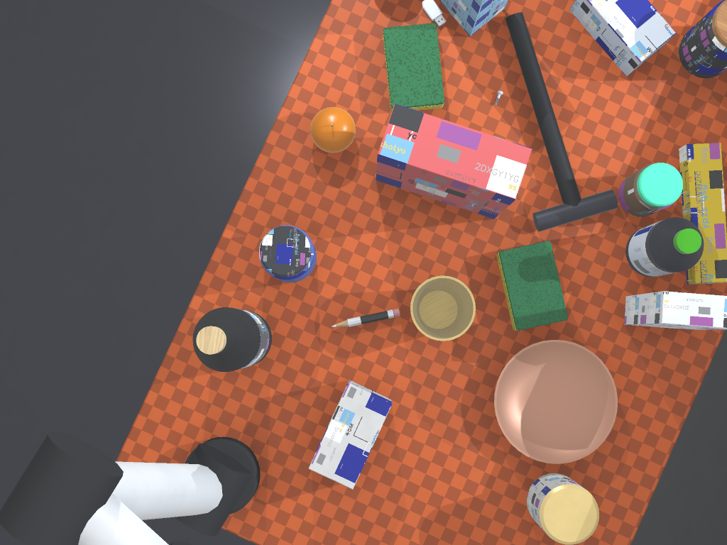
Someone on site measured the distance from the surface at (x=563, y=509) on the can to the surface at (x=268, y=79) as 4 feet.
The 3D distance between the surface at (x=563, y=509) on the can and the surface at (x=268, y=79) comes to 4 feet.
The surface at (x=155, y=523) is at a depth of 7 feet.
